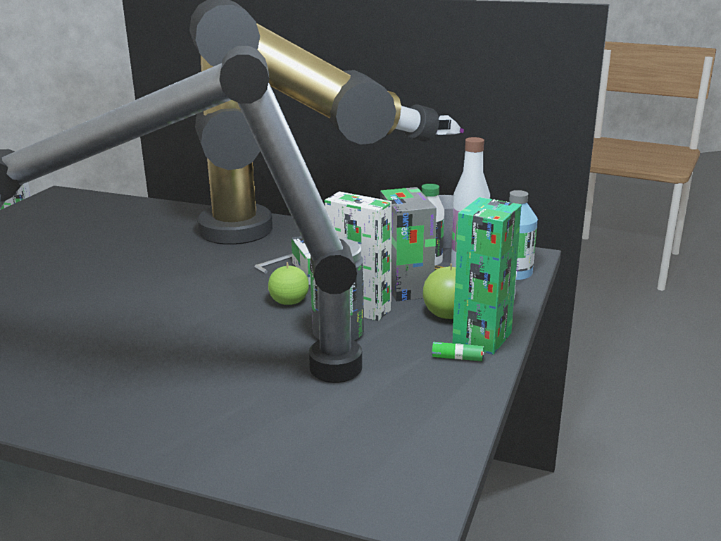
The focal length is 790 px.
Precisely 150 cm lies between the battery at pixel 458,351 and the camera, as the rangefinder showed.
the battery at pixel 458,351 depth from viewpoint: 150 cm
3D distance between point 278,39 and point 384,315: 72.7 cm
